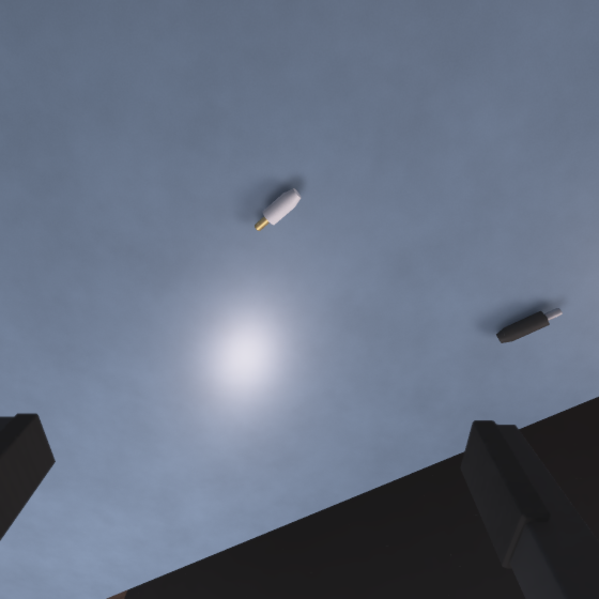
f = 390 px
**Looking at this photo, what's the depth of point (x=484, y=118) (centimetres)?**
22.8 cm

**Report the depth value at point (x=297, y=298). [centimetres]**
28.9 cm

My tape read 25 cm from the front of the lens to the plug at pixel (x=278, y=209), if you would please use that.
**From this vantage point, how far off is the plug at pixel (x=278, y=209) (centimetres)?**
25 cm

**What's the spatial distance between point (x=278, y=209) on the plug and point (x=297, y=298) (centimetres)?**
7.2 cm

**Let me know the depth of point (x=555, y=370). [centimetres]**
30.9 cm

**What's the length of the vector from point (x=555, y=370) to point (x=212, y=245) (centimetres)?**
28 cm

